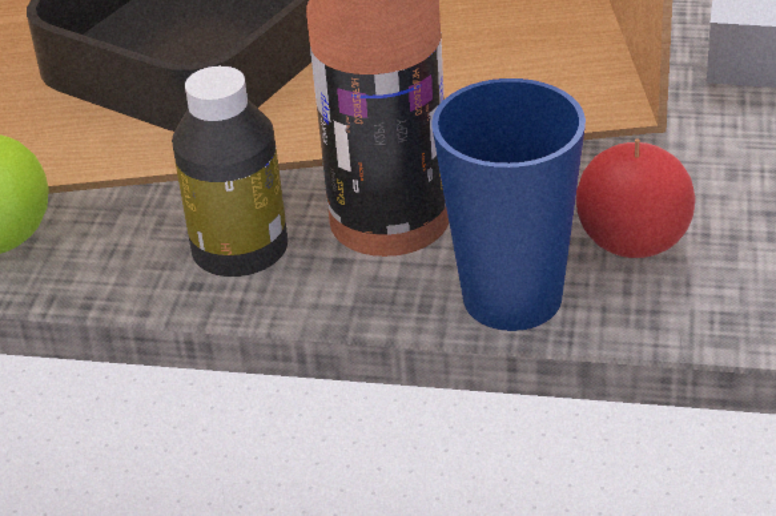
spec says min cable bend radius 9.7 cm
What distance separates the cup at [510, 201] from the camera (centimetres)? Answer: Approx. 72.2 cm
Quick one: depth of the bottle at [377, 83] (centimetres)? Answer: Approx. 76.8 cm
